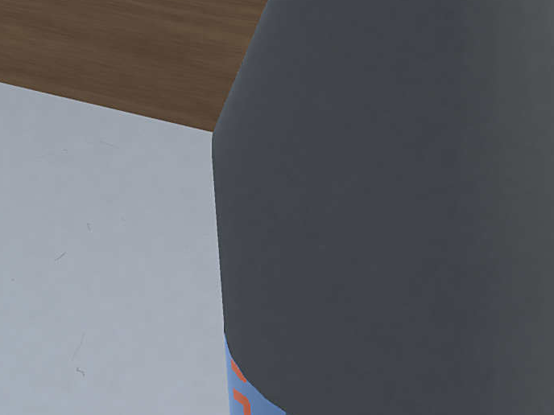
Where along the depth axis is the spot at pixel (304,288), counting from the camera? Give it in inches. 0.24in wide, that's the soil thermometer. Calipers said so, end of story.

8in.

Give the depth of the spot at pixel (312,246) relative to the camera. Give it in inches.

8in.

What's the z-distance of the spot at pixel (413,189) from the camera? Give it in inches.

7in.

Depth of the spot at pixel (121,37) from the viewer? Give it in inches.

40in.

